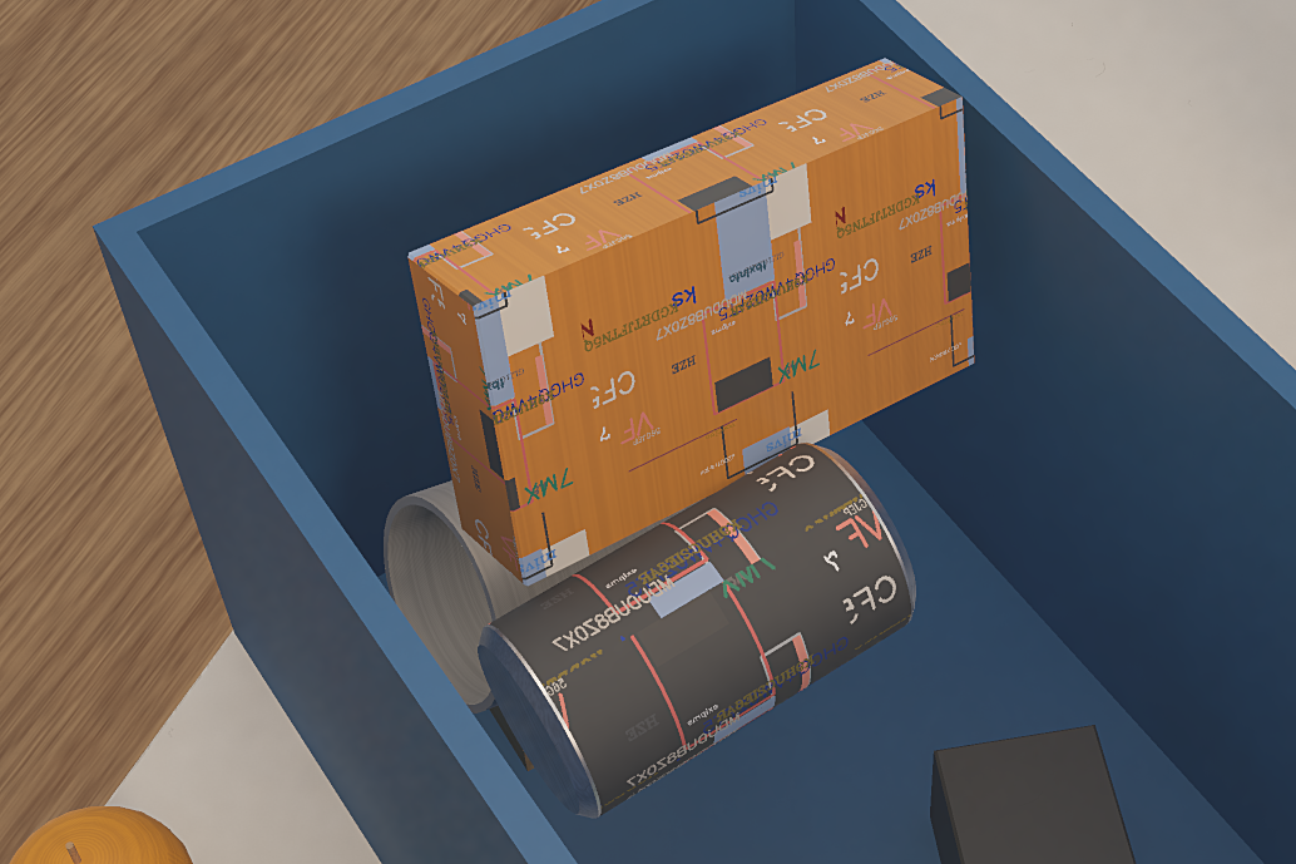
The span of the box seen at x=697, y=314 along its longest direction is 17.8 cm.
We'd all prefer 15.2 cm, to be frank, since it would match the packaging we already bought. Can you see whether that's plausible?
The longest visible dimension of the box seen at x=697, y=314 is 17.8 cm.
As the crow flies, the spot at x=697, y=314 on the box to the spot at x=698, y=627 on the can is 9.2 cm.
